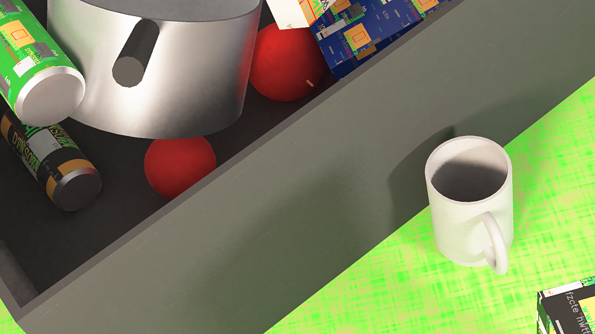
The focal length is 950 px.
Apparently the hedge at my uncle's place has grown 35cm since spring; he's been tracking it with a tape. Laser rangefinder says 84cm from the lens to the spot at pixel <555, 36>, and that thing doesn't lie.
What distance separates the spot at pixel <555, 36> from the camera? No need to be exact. 84cm
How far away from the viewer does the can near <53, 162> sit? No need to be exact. about 93cm
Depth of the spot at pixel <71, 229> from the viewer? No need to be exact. about 94cm
